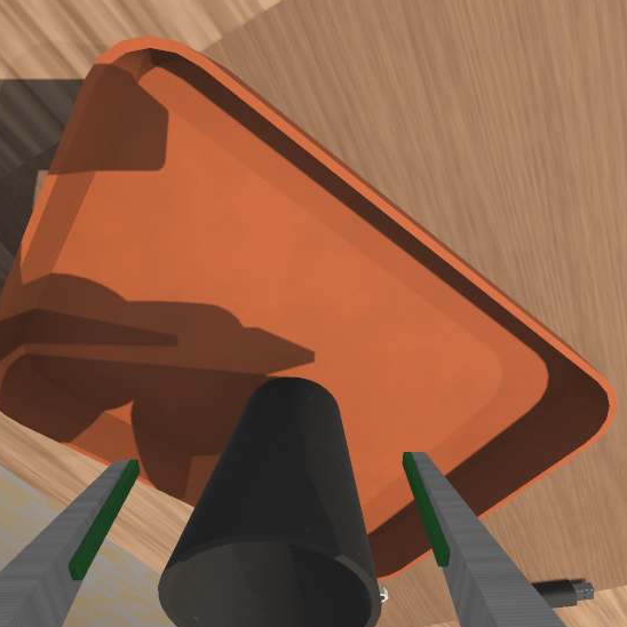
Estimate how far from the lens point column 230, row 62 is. 13.6 centimetres.
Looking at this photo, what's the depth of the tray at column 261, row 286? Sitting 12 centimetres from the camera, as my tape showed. 12 centimetres.
